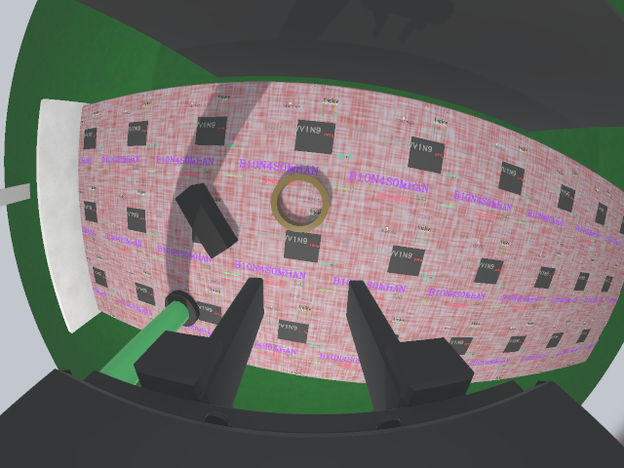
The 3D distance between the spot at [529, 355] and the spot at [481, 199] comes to 526 mm.
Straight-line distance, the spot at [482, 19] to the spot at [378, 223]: 581 mm.
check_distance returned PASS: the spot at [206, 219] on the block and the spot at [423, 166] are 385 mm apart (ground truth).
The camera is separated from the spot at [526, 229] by 398 mm.
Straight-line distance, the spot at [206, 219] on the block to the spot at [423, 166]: 385 mm.
